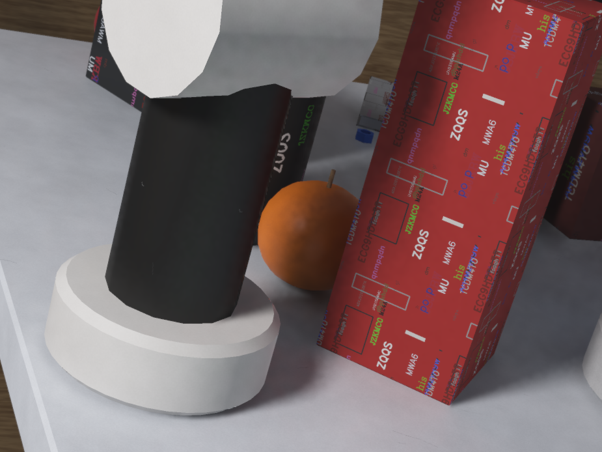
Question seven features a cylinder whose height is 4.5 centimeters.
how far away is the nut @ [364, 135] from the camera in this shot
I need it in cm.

96.6

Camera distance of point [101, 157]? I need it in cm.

79.5

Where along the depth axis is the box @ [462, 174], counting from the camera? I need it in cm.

58

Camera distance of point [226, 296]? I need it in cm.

54.9

